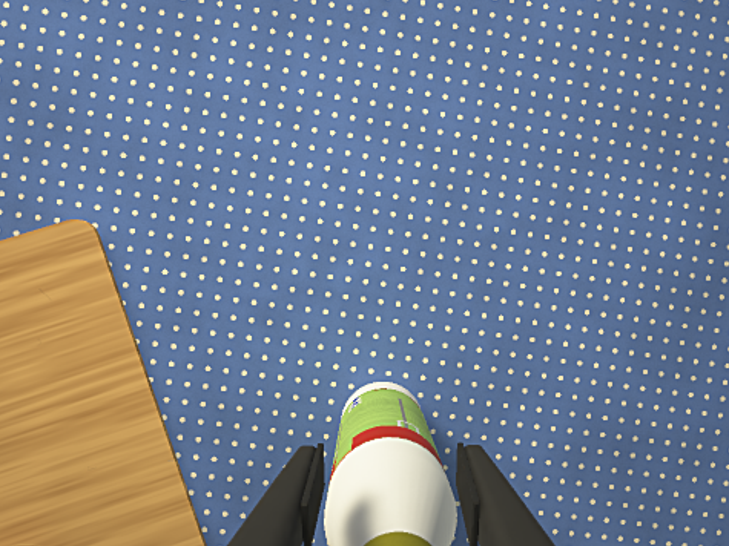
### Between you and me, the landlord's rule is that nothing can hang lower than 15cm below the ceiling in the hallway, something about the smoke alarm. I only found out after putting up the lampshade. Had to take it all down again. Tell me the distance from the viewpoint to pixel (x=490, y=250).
about 26.8cm

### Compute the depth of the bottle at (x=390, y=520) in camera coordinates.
about 13.9cm

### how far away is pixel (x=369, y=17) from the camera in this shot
about 26.7cm

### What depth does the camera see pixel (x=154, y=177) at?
about 26.9cm

